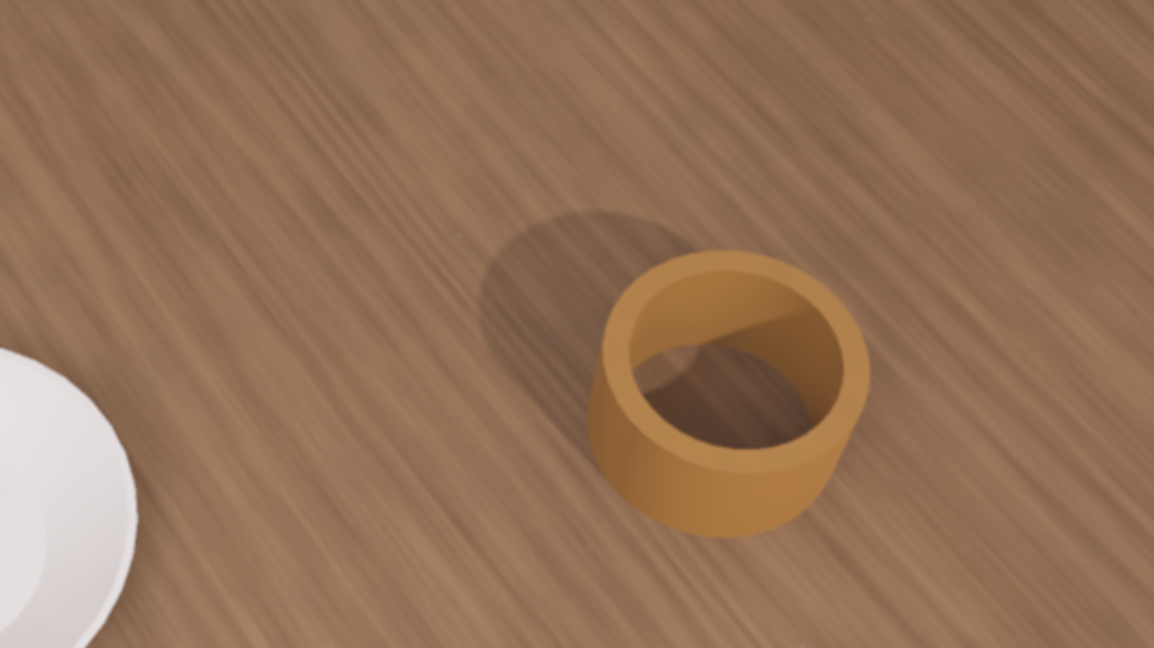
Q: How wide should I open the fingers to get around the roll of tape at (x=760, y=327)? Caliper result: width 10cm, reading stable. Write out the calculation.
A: True size = 10.0 cm, as given
No estimate is needed, so the answer is 10.0 cm.
